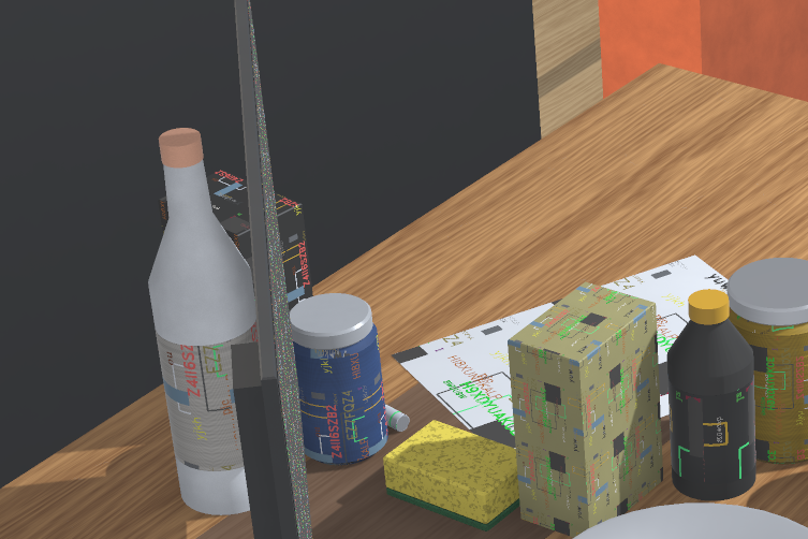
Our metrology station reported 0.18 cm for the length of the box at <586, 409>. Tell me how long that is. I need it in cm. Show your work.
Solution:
0.18 cm can't be right, so I'll go by the picture.
Depth ≈ 203.8 cm
Opposite edges: (580, 286), (590, 526)
Span in pixels = √((590 - 580)² + (526 - 286)²) = 240 px
Focal length ≈ 2760 px
Physical span = depth × span in pixels / focal length = 203.8 × 240 / 2760 = 17.7 cm
